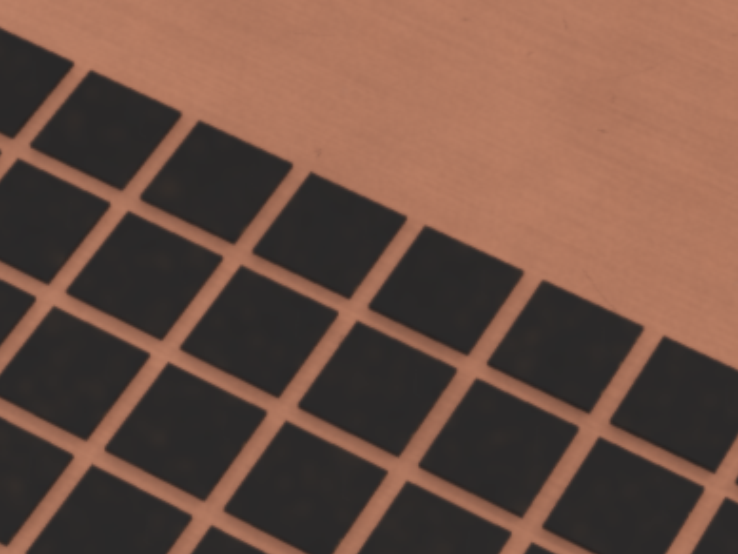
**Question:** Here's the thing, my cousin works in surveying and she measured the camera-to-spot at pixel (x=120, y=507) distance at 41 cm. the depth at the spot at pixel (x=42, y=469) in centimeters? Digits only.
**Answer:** 41.4

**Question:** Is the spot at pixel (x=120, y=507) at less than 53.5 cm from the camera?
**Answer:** yes

